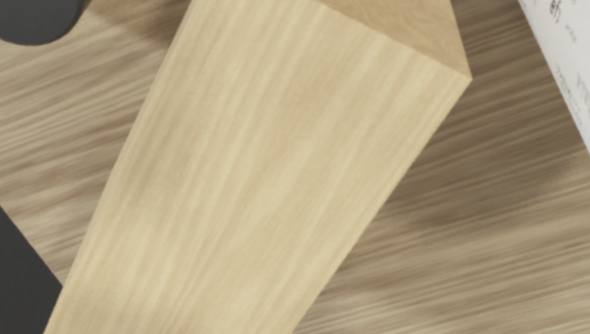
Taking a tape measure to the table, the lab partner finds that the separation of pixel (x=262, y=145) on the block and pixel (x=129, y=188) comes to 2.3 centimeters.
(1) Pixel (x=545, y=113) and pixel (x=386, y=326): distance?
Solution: 7.4 centimeters
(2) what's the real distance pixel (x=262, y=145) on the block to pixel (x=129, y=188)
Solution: 2.3 centimeters, as you mentioned.
